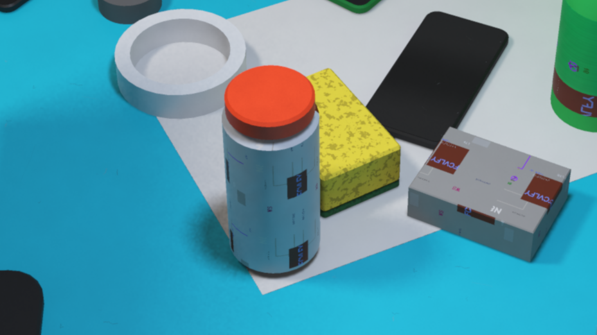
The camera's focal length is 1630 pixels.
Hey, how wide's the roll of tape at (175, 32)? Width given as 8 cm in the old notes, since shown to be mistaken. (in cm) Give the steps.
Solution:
Distance ≈ 121.4 cm
Endpoints: (116, 69), (245, 58)
Size in pixels = √((245 − 116)² + (69 − 58)²) = 129 px
Real size = distance × size in pixels / focal length = 121.4 × 129 / 1630 = 9.6 cm
